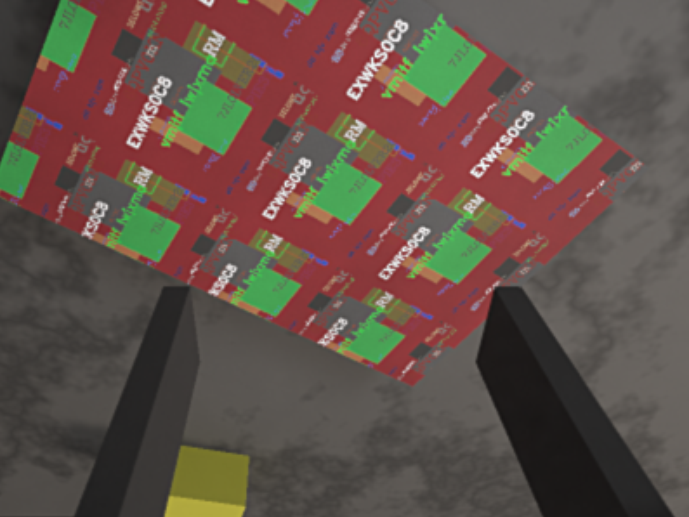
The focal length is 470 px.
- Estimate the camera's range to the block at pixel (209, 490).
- Depth: 30 cm.
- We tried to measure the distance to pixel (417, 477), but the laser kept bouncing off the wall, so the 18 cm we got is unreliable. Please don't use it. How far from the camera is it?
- I'd say 35.6 cm.
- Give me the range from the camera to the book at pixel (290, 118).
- 17 cm from the camera.
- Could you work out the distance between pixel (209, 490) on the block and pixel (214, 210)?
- Estimated: 19.5 cm.
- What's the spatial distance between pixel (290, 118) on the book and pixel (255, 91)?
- I'd say 1.7 cm.
